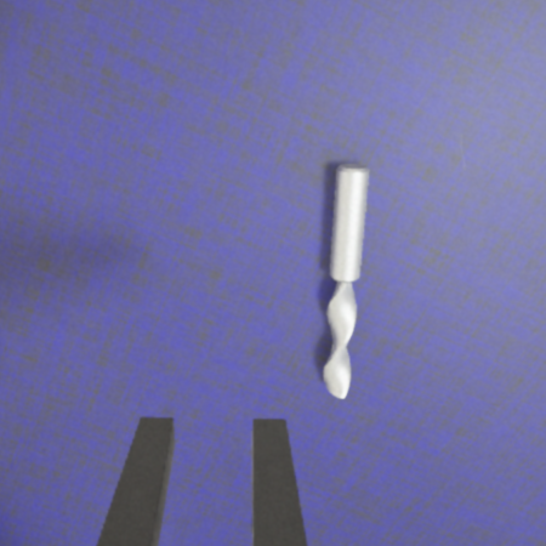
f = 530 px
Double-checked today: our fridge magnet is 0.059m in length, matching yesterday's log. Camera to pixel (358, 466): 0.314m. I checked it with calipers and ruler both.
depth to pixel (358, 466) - 0.314m
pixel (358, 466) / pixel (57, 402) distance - 0.178m
